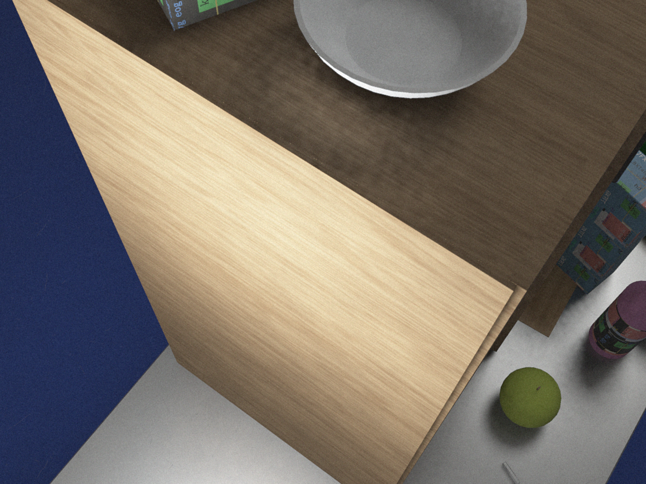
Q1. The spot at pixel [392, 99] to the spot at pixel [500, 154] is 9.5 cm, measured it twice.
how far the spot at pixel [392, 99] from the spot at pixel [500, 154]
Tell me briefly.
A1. Using the given value, 9.5 cm.

